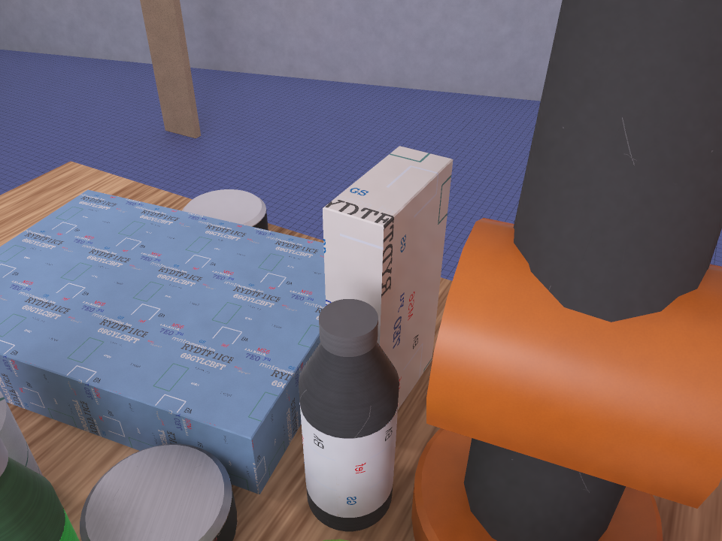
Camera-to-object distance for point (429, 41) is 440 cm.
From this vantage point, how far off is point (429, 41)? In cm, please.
440
